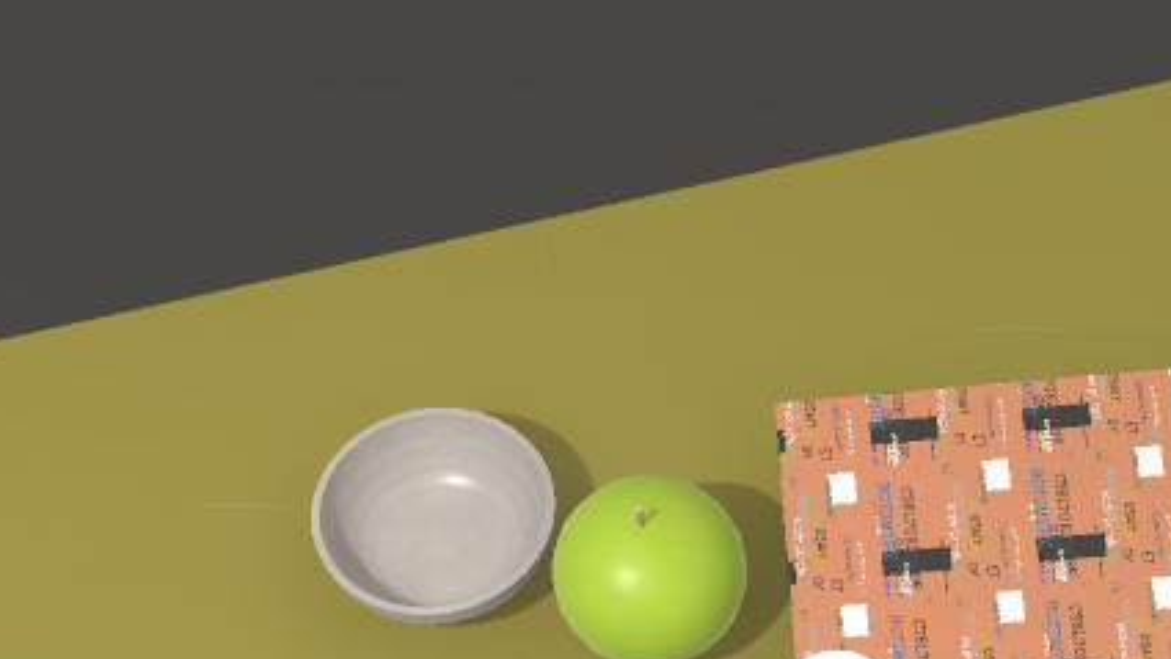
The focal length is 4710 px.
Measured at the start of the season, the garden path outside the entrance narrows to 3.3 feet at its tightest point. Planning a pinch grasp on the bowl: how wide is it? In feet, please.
The width across the bowl works out to 0.3 feet.

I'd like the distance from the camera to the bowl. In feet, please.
Along the camera's viewing axis, the bowl is 5.6 feet out.

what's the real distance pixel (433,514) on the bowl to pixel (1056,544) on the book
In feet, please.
Taking depth into account, pixel (433,514) on the bowl and pixel (1056,544) on the book are 0.8 feet apart.

